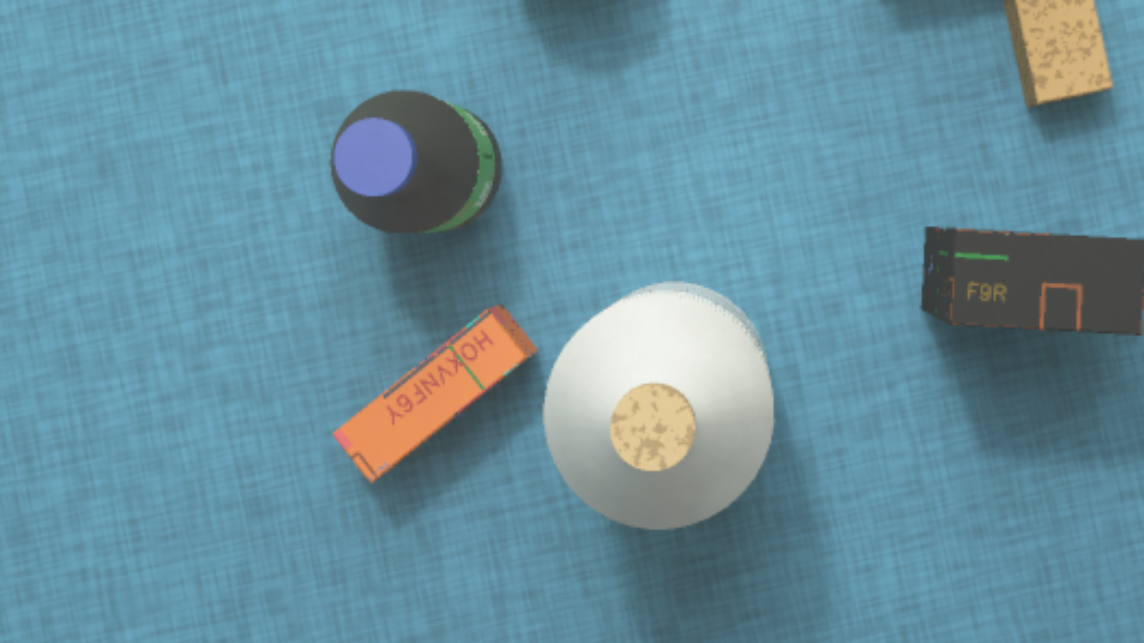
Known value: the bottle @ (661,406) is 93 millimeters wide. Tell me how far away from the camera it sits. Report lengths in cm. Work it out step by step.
True size = 9.3 cm, as given
Endpoints: (545, 406), (772, 406)
Size in the image = 772 - 545 = 227 px
Focal length ~ 2790 px
Depth = focal length * true size / size in the image = 2790 * 9.3 / 227 = 114.3 cm
